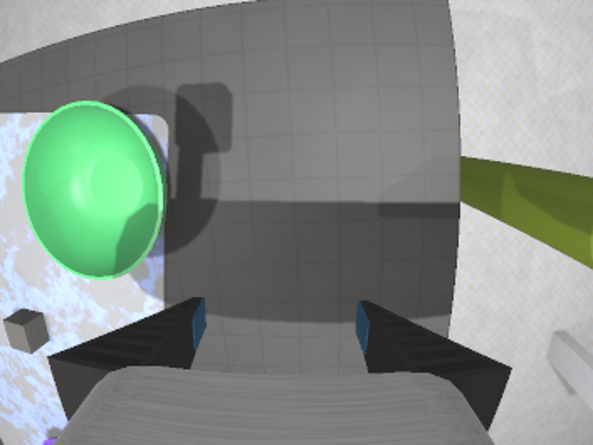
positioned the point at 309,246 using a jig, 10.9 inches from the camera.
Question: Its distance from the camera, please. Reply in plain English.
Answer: The camera is 10.9 inches from the point at 309,246.

